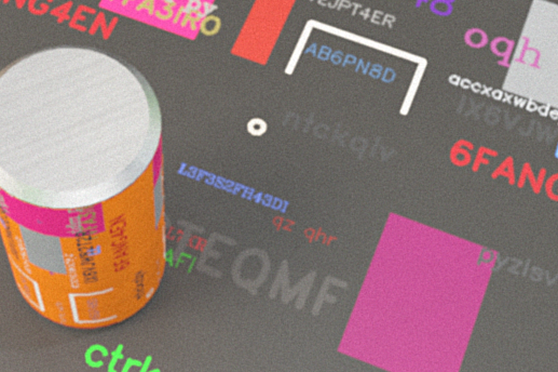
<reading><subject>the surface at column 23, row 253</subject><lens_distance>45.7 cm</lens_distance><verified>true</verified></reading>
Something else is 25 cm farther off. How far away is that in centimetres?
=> 70.7 cm.
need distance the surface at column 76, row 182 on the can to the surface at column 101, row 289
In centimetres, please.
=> 7.9 cm.
